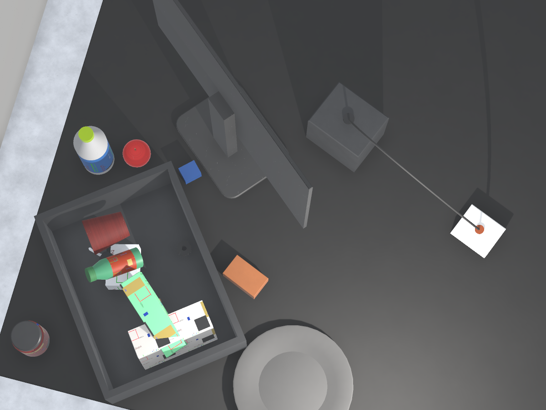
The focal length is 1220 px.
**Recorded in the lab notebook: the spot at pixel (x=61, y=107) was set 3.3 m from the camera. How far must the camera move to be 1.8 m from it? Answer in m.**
It works out to 1.5 m.

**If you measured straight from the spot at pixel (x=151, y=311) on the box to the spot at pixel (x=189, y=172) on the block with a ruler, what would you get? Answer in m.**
Straight line: 0.33 m.

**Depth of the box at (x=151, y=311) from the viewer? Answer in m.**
The depth is 2.46 m.

